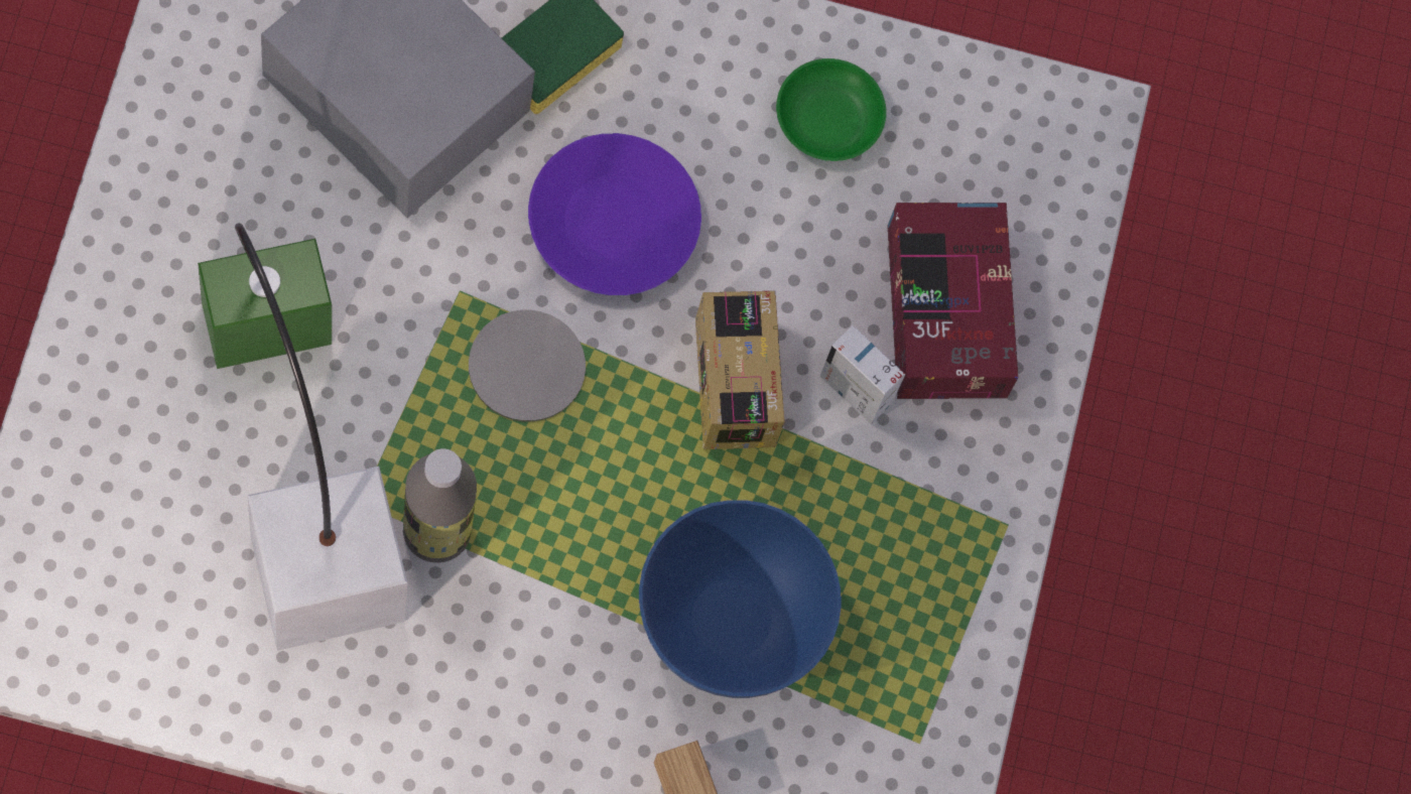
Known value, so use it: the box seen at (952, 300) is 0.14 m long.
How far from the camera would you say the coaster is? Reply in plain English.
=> The coaster has a depth from the camera of 2.6 m.
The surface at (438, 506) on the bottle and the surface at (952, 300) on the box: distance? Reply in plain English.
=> Between the surface at (438, 506) on the bottle and the surface at (952, 300) on the box, the distance is 0.41 m.
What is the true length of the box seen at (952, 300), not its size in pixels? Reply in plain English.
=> The span of the box seen at (952, 300) along its longest direction is 0.14 m.
